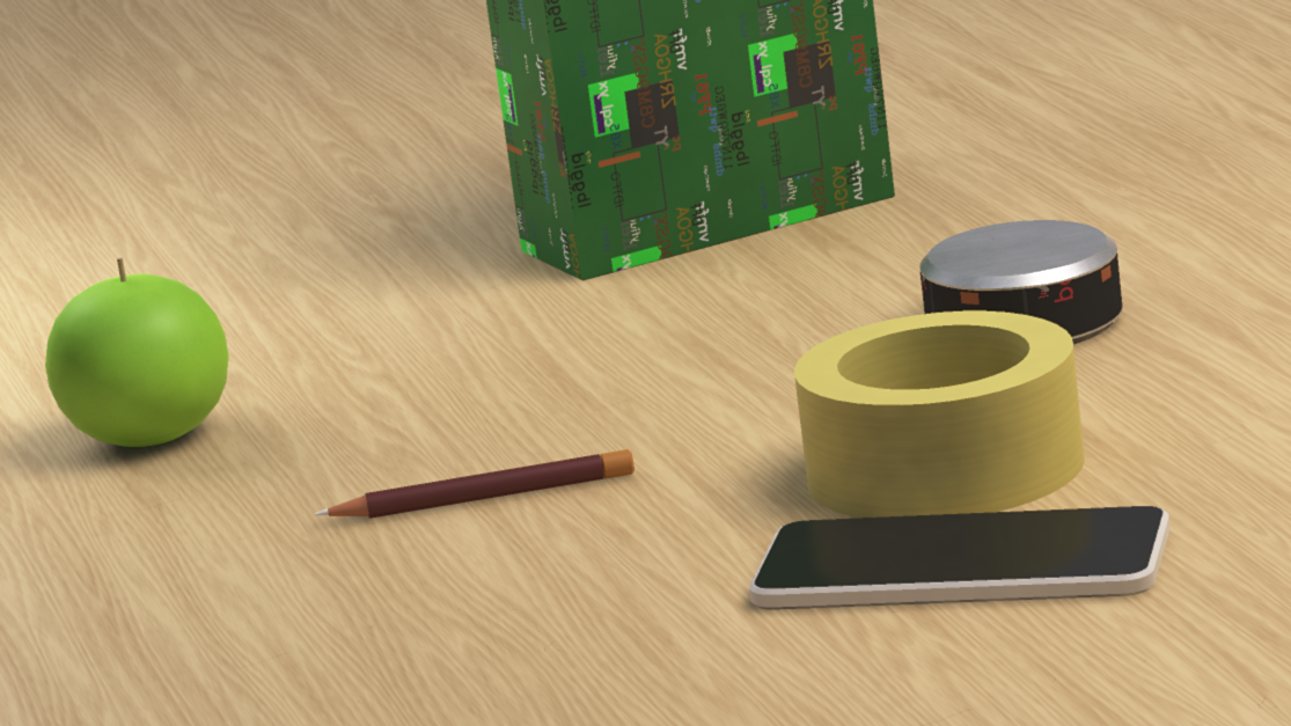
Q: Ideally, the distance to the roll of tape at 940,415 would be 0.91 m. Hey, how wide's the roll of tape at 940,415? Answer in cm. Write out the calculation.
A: Depth ≈ 176.0 cm
Edges: (802, 428), (1078, 401)
Size in pixels = √((1078 - 802)² + (428 - 401)²) = 277 px
Focal length ≈ 4540 px
True size = depth × size in pixels / focal length = 176.0 × 277 / 4540 = 10.7 cm
